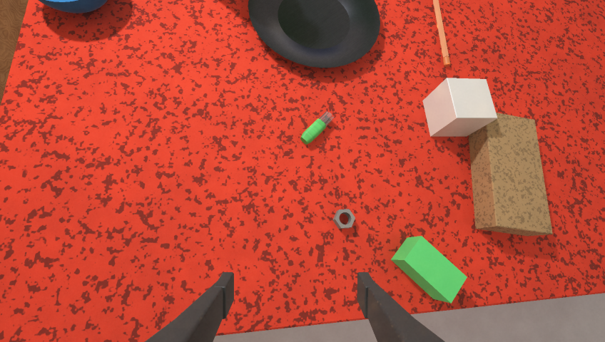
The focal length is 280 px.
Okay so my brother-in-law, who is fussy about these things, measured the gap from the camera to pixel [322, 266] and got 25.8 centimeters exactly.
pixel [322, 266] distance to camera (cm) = 25.8
